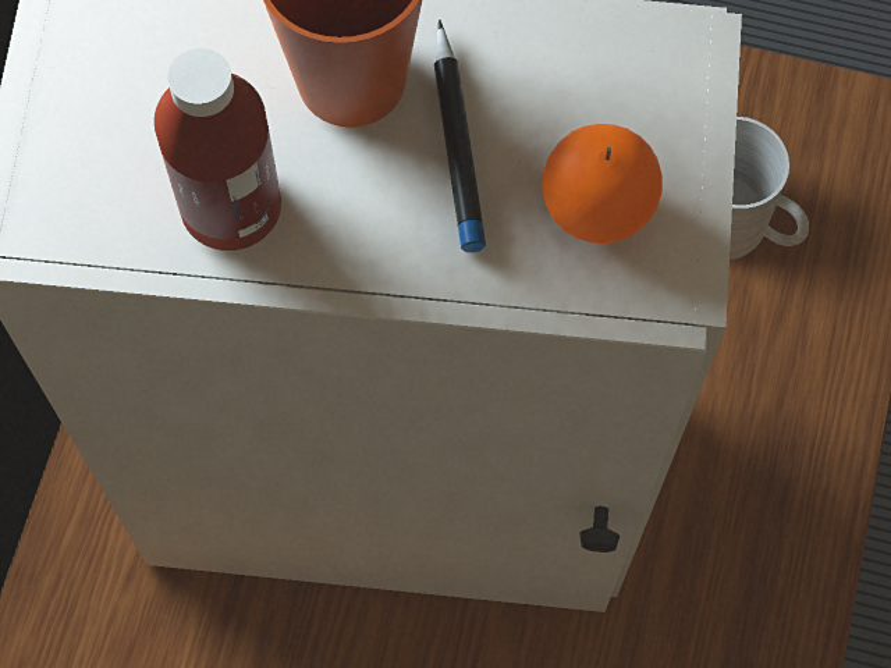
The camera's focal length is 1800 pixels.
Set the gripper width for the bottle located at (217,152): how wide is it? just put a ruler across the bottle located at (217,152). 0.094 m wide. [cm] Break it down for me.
Real size ≈ 9.4 cm (as stated)
So the width is 9.4 cm.
